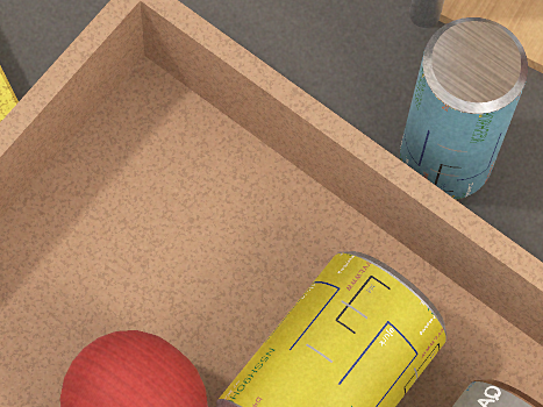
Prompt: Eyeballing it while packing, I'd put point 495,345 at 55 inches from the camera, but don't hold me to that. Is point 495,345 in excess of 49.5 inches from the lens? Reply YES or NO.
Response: NO

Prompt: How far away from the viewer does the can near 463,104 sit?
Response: 37.2 inches from the camera.

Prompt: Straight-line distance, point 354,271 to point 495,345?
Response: Looks like 4.3 inches.

